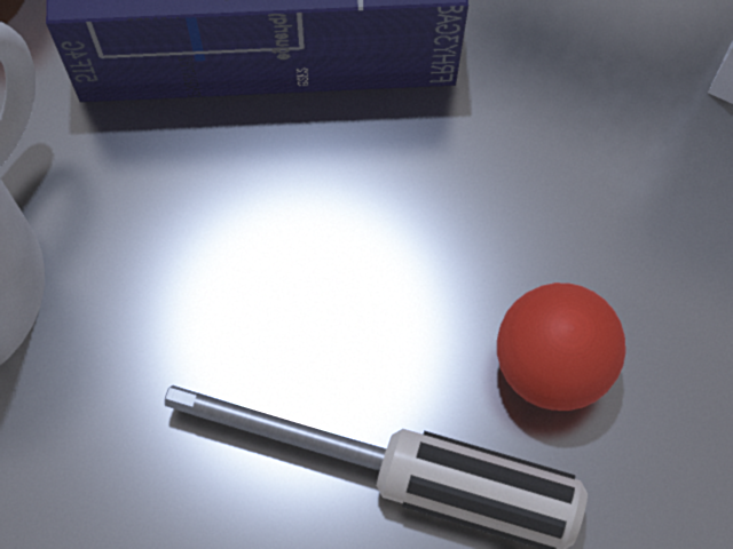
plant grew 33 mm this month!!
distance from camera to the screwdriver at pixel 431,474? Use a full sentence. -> Relative to the camera, the screwdriver at pixel 431,474 sits at a depth of 423 mm.
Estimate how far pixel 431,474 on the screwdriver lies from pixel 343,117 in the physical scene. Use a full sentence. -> The segment joining pixel 431,474 on the screwdriver and pixel 343,117 has a length of 144 mm.
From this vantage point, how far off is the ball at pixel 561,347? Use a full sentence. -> Measured from the camera, the ball at pixel 561,347 is 420 mm away.
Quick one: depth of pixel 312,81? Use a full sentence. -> The range from the camera to pixel 312,81 is 487 mm.
